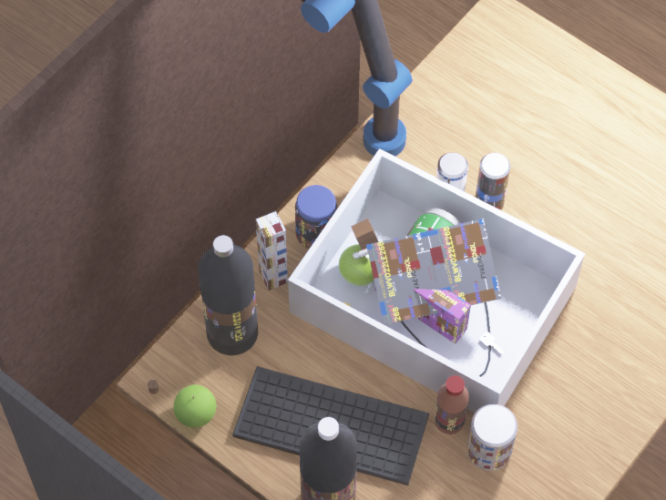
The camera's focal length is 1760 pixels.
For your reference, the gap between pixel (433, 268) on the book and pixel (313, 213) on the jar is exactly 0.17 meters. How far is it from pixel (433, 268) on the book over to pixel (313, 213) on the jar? Straight line: 0.17 meters.
